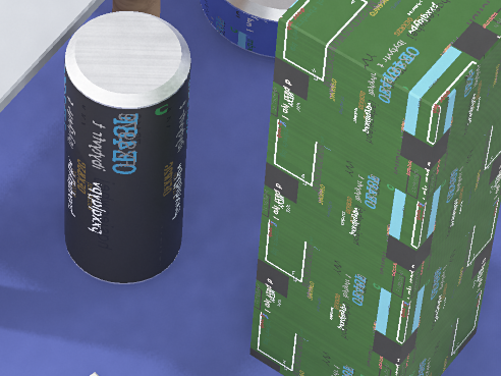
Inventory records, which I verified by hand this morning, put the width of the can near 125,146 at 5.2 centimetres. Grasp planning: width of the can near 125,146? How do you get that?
Physical span ≈ 5.2 cm (as stated)
Answer: 5.2 cm
